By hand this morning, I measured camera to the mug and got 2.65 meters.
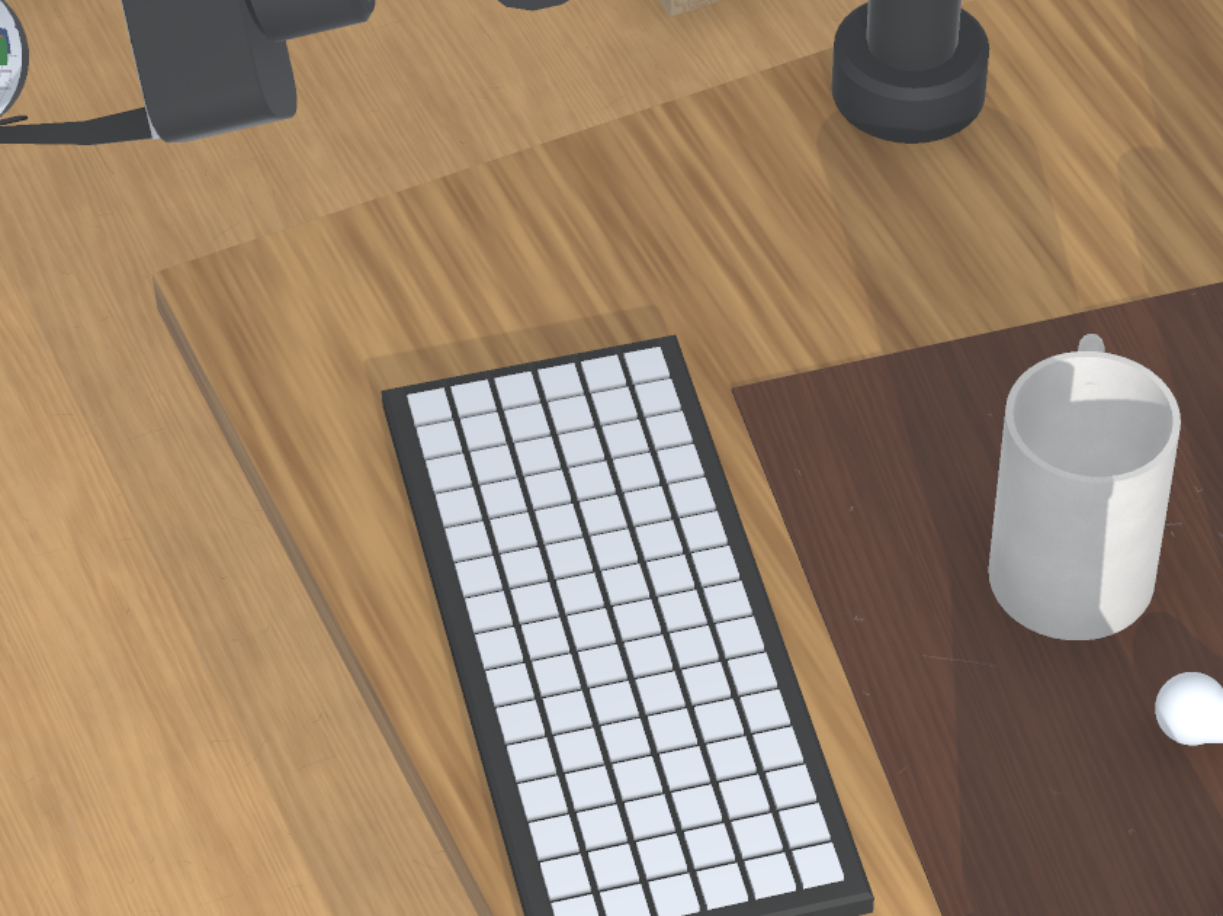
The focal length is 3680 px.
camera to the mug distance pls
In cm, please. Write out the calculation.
Depth ≈ 265.0 cm (your figure)
So the depth is 265.0 cm.
